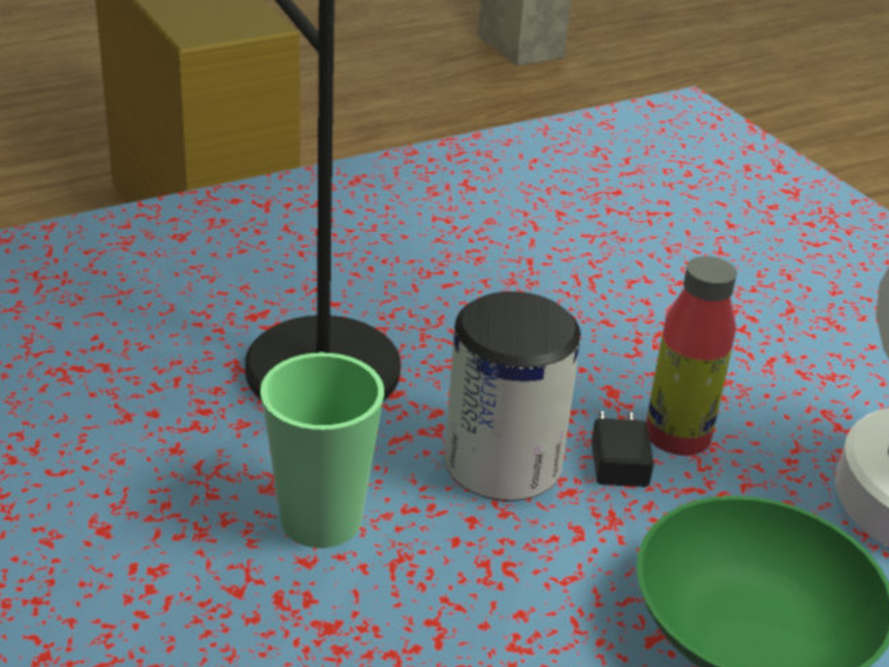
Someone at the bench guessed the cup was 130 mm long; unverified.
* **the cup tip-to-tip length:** 111 mm
